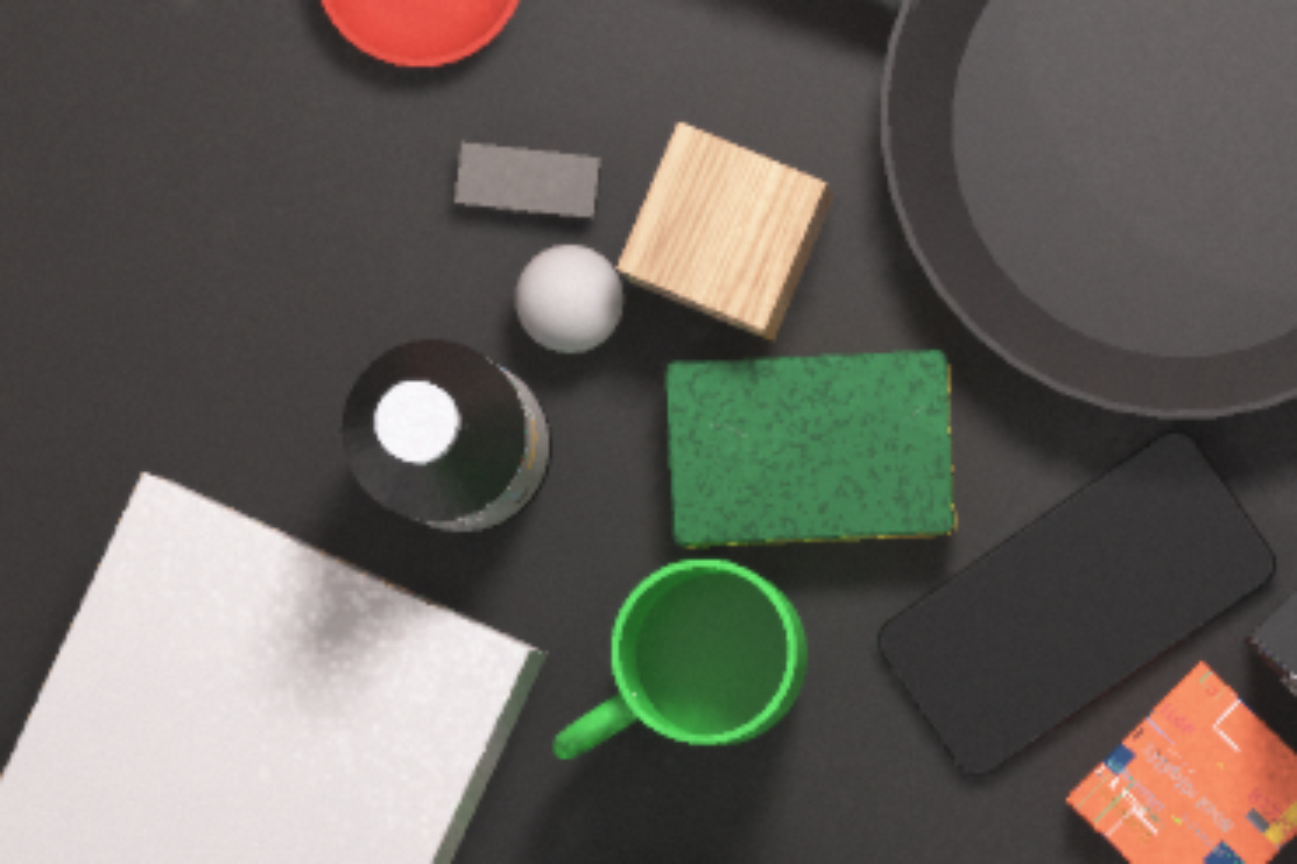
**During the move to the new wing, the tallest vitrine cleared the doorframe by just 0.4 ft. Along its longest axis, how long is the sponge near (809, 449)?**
Roughly 0.4 ft.

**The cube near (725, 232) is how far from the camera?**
Roughly 7.7 ft.

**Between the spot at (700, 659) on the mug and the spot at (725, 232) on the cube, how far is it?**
Roughly 0.6 ft.

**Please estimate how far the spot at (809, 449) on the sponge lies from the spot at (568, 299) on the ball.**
Roughly 0.4 ft.

